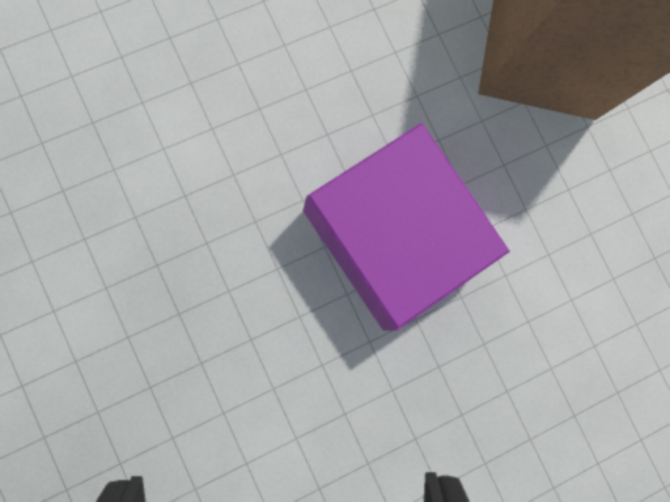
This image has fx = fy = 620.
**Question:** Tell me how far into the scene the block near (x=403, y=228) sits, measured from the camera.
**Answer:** 169 millimeters

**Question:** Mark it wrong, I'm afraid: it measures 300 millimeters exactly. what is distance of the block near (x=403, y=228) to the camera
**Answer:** 300 millimeters

